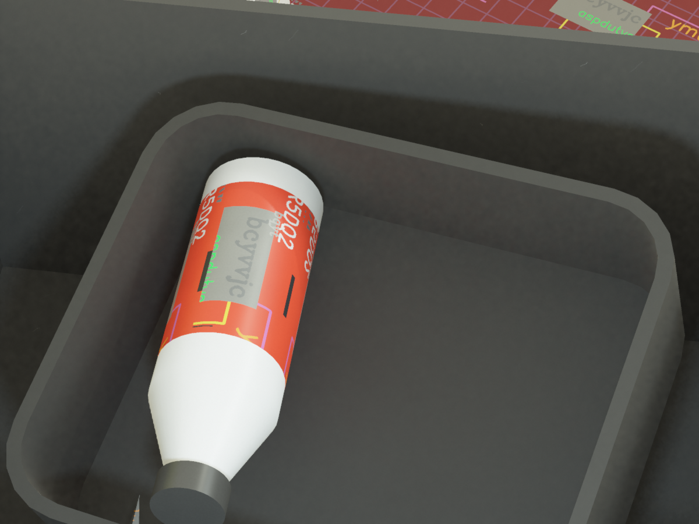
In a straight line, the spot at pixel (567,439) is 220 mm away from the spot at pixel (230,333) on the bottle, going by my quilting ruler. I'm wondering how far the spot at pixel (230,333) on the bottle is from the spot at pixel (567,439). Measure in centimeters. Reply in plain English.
The distance from the spot at pixel (230,333) on the bottle to the spot at pixel (567,439) is 22 cm.

